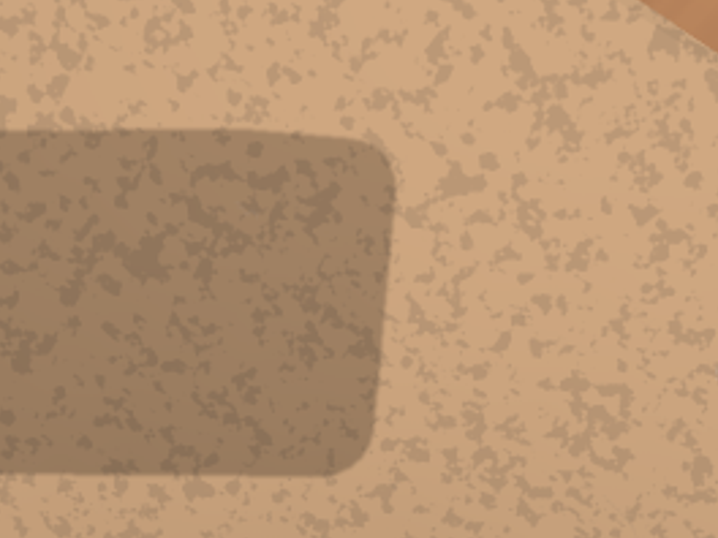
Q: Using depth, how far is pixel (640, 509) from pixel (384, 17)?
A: Around 4 cm, point to point.
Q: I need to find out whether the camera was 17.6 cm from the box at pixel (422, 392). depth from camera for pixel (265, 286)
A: Looks like 8.2 cm.
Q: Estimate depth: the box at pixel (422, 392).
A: That's 8.2 cm.
